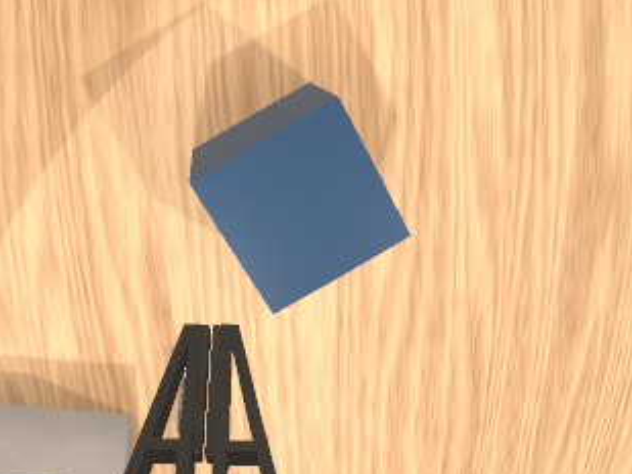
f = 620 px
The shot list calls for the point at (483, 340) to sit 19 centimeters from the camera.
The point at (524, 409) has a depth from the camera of 35.3 centimeters.
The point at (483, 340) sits 32.9 centimeters from the camera.
